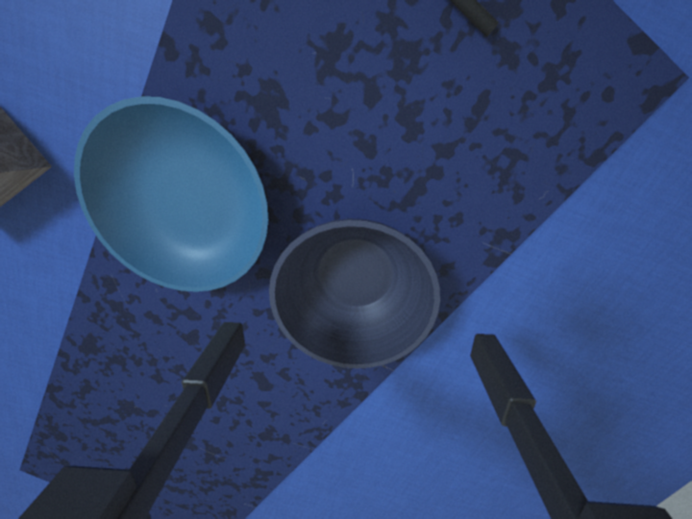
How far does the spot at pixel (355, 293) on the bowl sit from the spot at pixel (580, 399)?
approx. 7.6 inches
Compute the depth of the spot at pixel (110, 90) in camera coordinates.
approx. 6.5 inches
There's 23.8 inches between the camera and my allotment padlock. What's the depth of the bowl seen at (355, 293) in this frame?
approx. 7.8 inches
